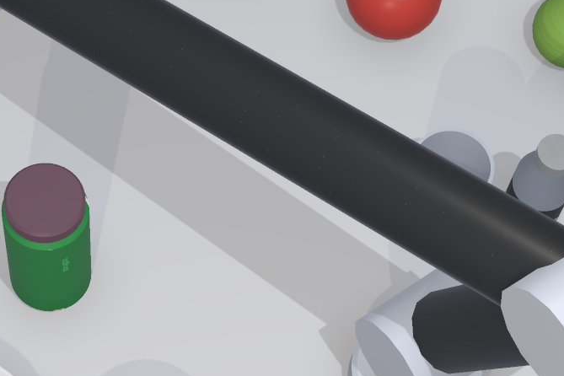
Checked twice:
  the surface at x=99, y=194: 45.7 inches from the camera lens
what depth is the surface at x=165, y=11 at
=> 37.3 inches.
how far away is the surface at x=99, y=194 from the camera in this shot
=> 45.7 inches.
